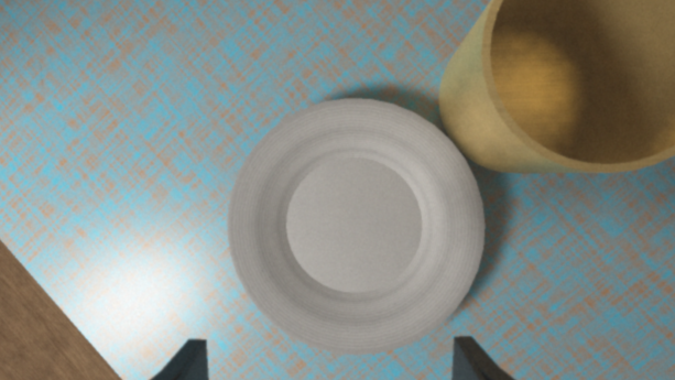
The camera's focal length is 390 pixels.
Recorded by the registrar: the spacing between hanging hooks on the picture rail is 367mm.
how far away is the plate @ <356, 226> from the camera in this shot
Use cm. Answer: 23.2 cm
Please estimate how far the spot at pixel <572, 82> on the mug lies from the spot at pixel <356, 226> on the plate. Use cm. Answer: 14.4 cm
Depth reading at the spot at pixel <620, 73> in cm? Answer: 19.4 cm
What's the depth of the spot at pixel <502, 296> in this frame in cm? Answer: 23.1 cm
